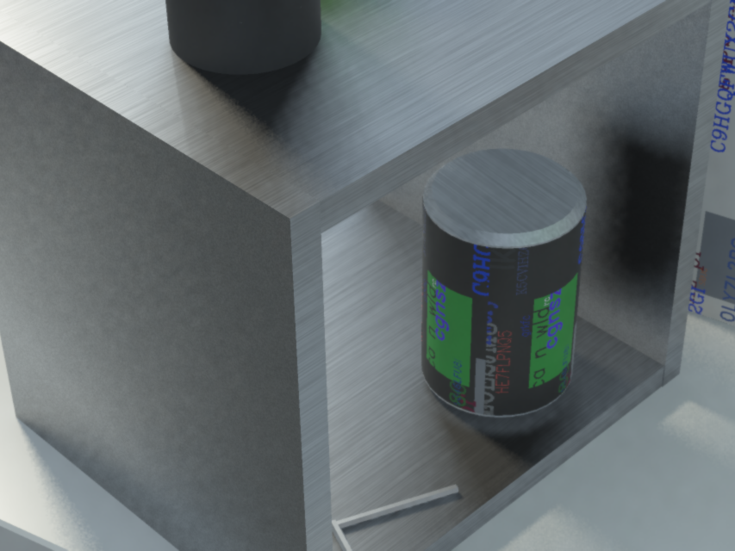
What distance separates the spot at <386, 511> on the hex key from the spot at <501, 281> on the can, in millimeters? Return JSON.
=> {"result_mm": 115}
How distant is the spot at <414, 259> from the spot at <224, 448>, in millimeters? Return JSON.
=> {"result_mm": 249}
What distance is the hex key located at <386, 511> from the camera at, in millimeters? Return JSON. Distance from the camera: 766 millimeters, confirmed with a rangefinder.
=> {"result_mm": 766}
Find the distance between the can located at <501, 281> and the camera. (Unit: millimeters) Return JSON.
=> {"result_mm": 760}
